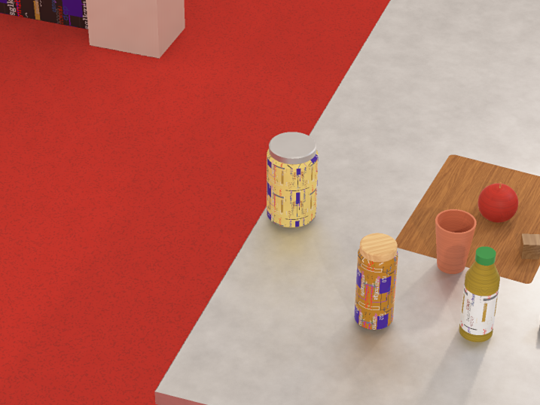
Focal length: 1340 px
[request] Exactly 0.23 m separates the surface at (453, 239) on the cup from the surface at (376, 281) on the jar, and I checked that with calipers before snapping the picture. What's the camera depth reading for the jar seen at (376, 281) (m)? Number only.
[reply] 2.41
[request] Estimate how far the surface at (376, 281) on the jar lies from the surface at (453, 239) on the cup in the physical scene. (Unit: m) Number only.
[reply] 0.23
